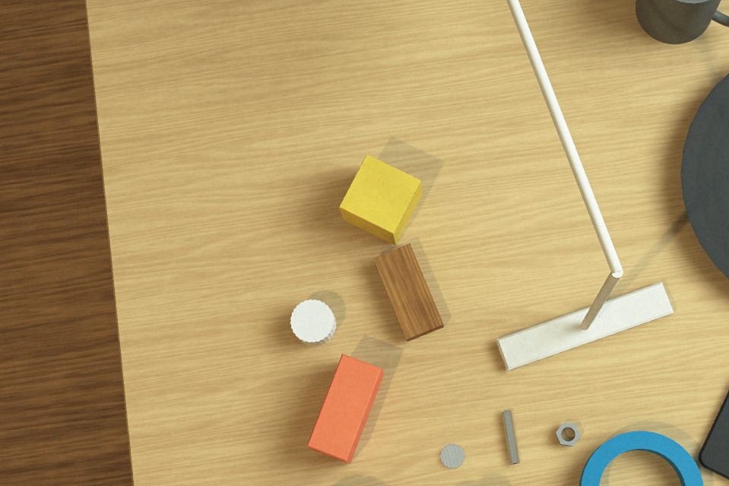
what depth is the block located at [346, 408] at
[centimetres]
126

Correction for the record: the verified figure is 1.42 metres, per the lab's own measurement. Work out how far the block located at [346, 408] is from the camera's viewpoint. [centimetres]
142

